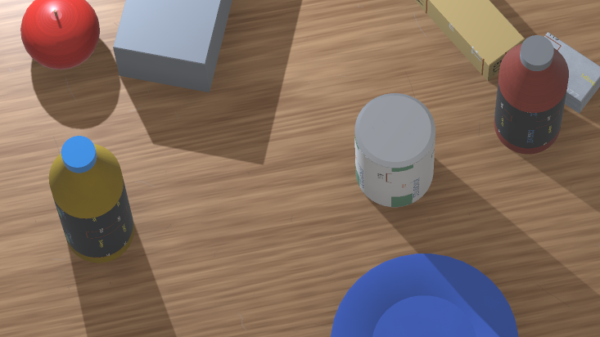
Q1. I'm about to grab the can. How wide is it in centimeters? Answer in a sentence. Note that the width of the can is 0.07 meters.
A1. The can has a width of 7 cm.

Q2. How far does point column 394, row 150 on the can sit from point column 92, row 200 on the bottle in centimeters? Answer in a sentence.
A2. The vector from point column 92, row 200 on the bottle to point column 394, row 150 on the can has a length of 27 cm.

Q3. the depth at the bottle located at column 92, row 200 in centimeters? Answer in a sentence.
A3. Relative to the camera, the bottle located at column 92, row 200 sits at a depth of 231 cm.

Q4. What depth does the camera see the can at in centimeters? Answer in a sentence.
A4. The camera is separated from the can by 237 cm.

